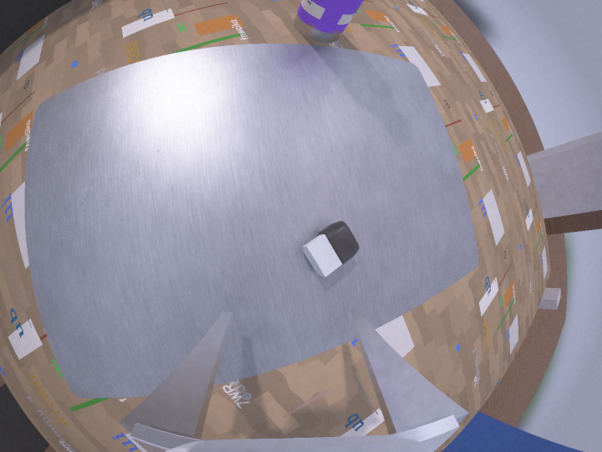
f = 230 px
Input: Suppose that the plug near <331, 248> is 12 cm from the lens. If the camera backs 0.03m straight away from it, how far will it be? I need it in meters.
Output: 0.15
